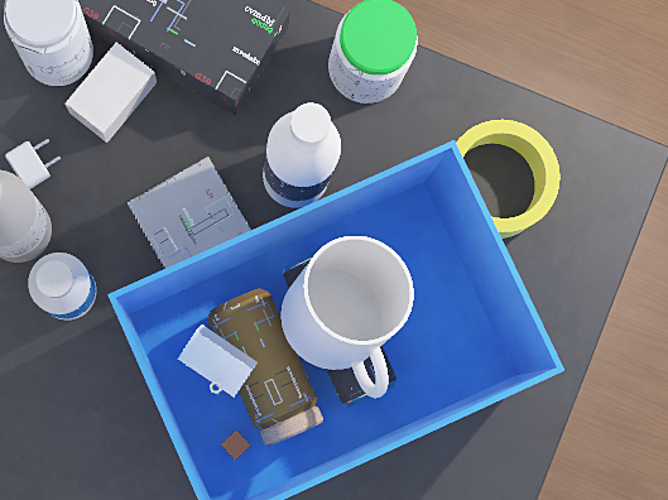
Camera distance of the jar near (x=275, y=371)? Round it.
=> 1.27 metres
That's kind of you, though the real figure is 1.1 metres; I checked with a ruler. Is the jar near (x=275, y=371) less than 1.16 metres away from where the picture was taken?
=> yes
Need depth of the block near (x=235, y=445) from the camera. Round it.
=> 1.13 metres
